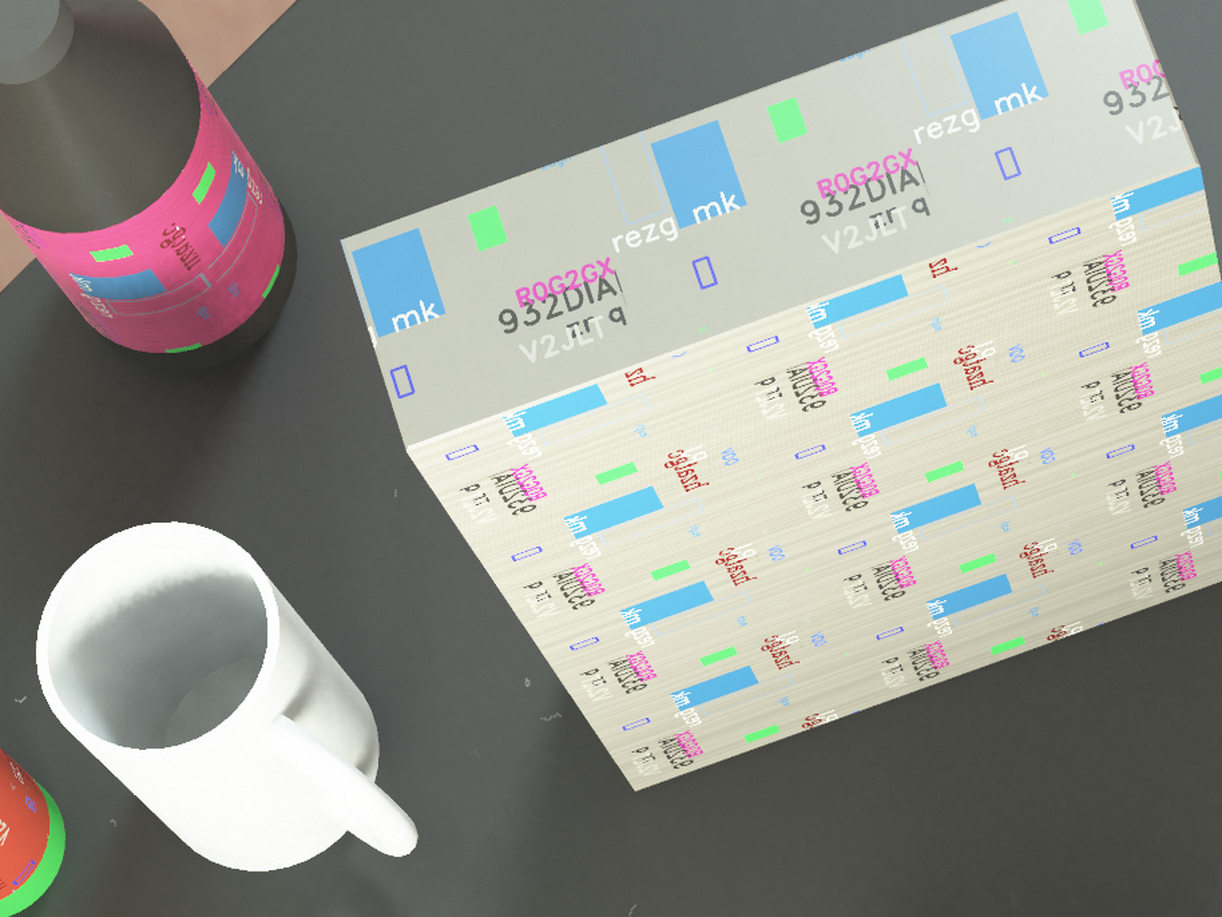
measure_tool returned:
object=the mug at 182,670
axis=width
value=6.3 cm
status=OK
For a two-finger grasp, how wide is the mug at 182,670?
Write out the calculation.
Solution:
True size = 6.3 cm (your figure)
There's nothing to calculate: the width is 6.3 cm.
